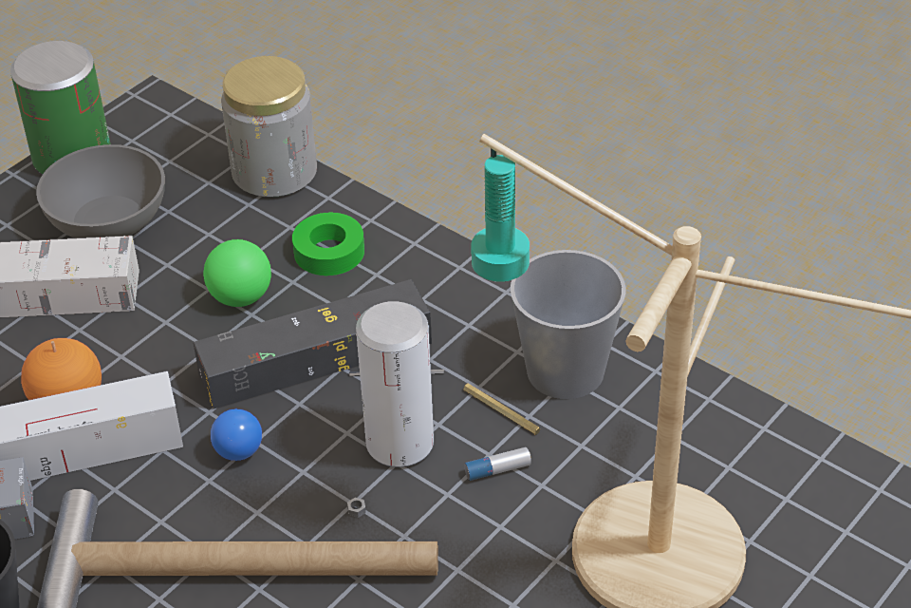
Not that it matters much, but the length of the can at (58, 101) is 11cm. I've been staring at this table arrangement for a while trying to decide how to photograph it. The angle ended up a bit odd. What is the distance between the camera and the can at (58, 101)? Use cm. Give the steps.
Actual size ≈ 11.0 cm (given)
Opposite edges: (46, 42), (72, 152)
Size in the image = sqrt((72 - 46)^2 + (152 - 42)^2) = 113 px
Focal length ≈ 1740 px
Depth = focal length * actual size / size in the image = 1740 * 11.0 / 113 = 169.4 cm
